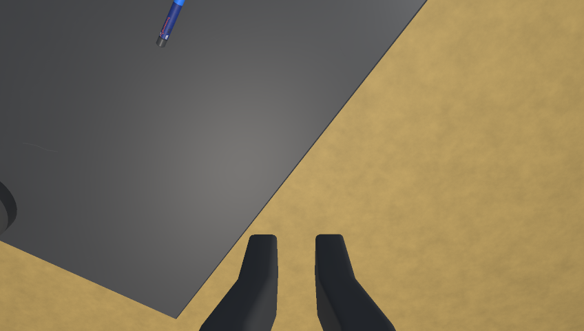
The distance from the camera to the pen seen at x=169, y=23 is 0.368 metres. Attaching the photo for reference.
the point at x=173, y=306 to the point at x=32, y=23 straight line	0.371 metres
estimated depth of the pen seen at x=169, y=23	0.368 metres
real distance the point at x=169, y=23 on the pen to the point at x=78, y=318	1.663 metres
